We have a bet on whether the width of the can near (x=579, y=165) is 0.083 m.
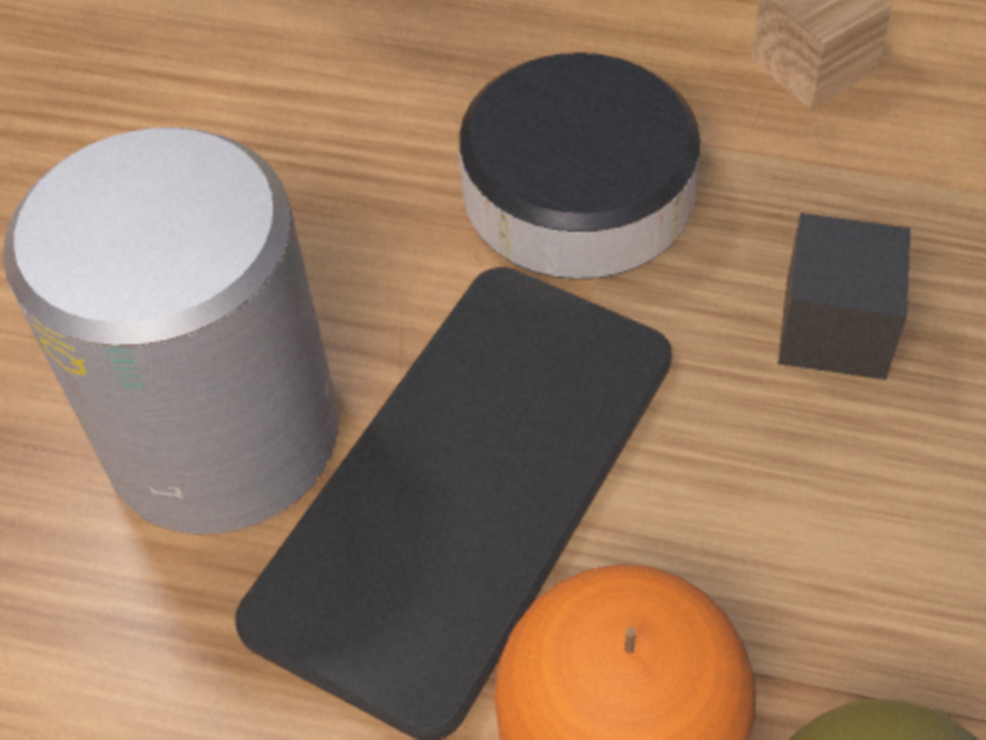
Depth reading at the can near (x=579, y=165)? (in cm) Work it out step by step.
Physical span ≈ 8.1 cm
Edges: (461, 166), (696, 166)
Span in the image = 696 − 461 = 235 px
Focal length ≈ 1420 px
Depth = focal length × physical span ÷ span in the image = 1420 × 8.1 ÷ 235 = 48.9 cm
